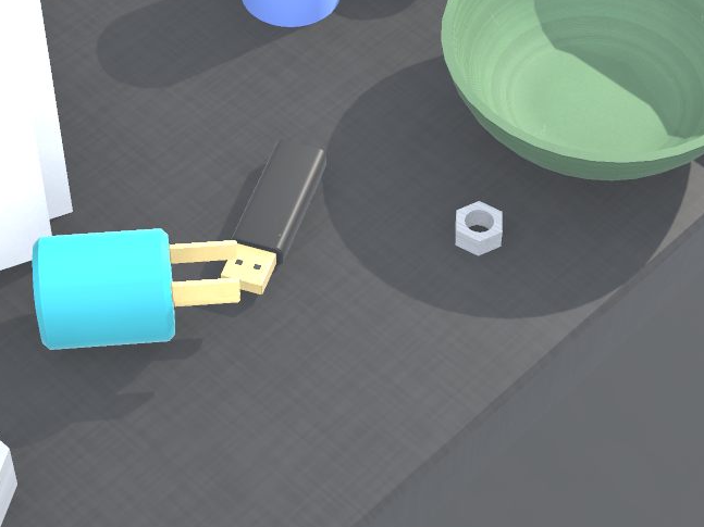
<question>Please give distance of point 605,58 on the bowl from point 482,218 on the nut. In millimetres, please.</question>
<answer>74 millimetres</answer>
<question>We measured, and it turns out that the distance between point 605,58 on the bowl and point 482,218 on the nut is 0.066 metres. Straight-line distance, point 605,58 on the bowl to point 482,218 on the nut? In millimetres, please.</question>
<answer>66 millimetres</answer>
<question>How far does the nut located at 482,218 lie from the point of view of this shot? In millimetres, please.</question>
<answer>501 millimetres</answer>
